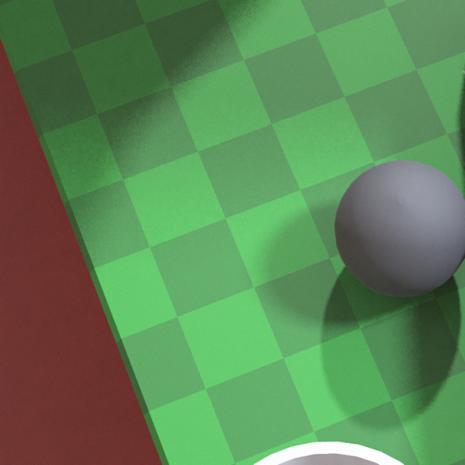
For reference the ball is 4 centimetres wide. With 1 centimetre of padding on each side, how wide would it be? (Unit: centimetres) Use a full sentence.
Going by the figure you gave, it's 6 centimetres.
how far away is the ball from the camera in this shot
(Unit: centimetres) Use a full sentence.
Seen from the camera, the ball lies at a depth of 55 centimetres.
